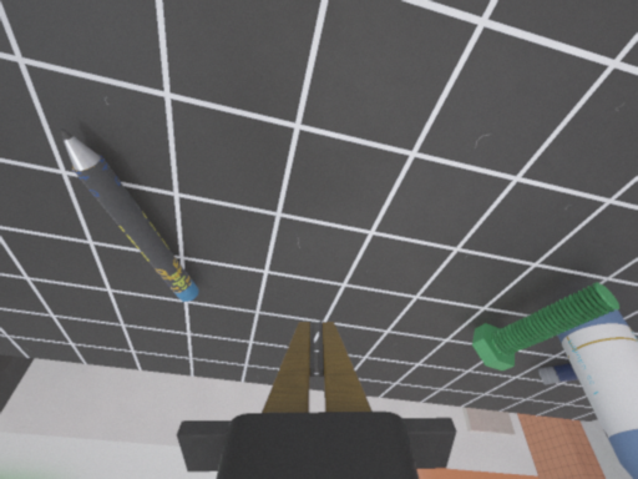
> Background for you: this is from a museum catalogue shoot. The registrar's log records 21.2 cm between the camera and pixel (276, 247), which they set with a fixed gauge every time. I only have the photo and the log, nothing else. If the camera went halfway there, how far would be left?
10.6 cm
